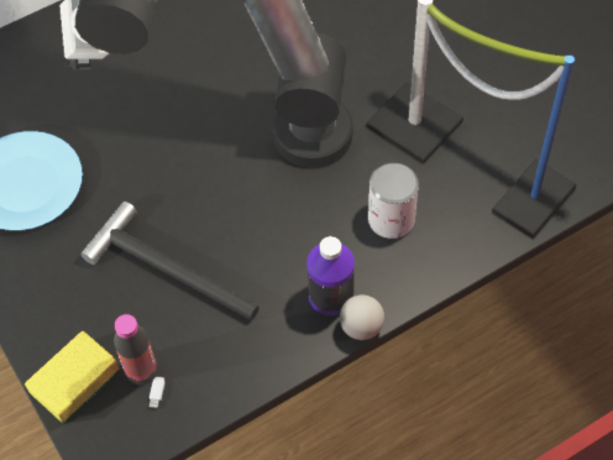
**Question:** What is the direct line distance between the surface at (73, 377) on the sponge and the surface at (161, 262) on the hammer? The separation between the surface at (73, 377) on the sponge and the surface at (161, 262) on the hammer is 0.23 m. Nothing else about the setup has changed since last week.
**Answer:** 0.23 m

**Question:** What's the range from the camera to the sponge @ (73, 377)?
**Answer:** 1.76 m

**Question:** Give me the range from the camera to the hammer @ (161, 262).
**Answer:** 1.87 m

